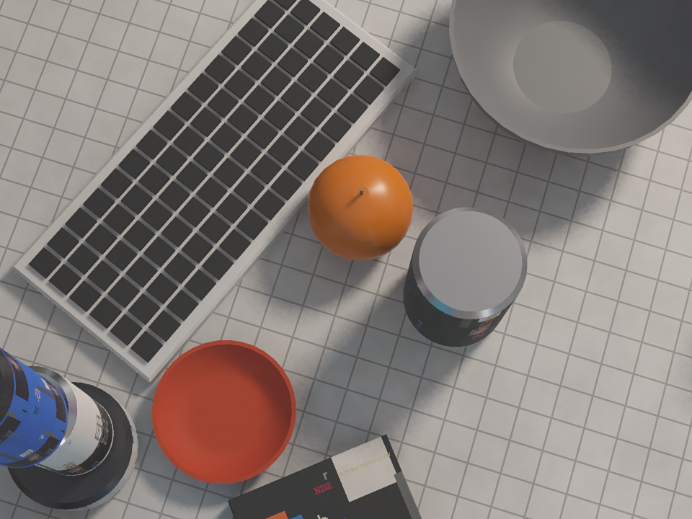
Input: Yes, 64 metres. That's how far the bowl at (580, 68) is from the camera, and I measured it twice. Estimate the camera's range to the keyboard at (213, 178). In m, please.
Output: About 0.912 metres from the camera.
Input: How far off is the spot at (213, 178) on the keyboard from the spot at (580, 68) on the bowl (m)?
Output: About 0.289 metres.
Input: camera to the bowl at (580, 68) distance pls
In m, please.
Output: I think there's been a mix-up: it looks like 0.948 metres, not 64 metres.
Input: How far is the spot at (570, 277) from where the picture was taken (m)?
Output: I'd say 0.912 metres.
